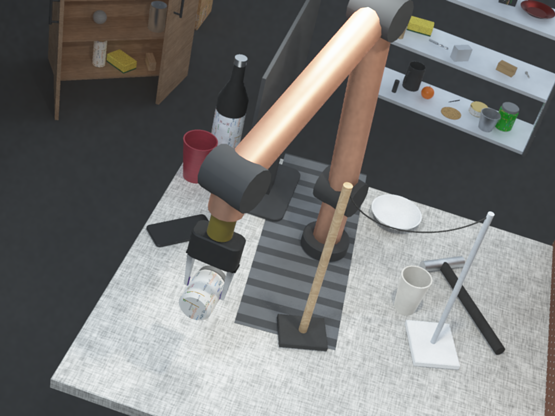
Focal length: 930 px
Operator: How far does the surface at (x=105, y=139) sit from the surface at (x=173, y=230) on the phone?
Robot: 152 cm.
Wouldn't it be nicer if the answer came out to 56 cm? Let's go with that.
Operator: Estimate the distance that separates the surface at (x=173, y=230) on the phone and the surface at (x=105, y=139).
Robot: 152 cm.
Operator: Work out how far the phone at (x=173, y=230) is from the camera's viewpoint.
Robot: 213 cm.
